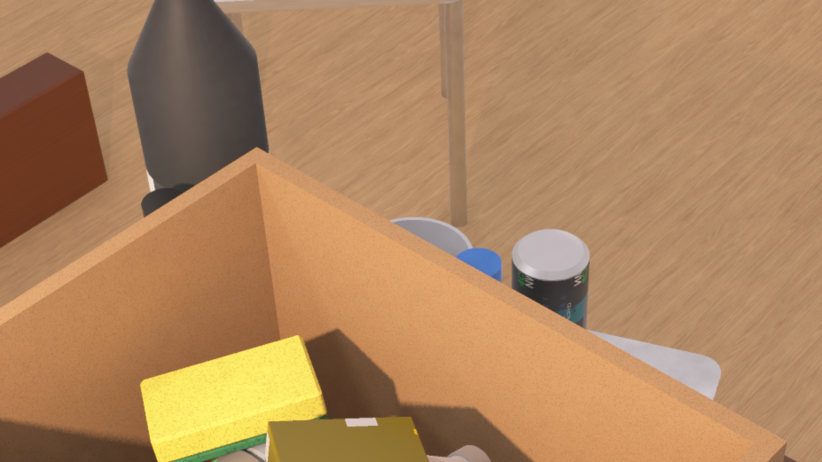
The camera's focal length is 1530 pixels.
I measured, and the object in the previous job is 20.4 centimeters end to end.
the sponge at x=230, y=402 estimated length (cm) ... 10.3
